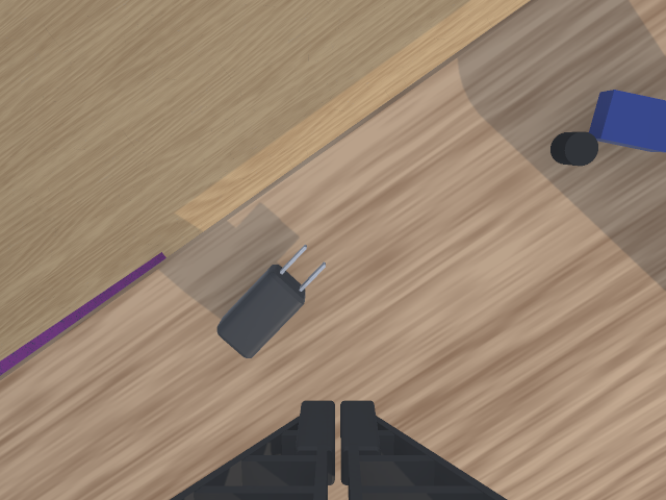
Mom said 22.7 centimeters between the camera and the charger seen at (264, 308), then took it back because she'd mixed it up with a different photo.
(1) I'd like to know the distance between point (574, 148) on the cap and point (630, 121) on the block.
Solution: approximately 2.9 centimeters
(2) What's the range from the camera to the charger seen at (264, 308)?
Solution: approximately 26.7 centimeters
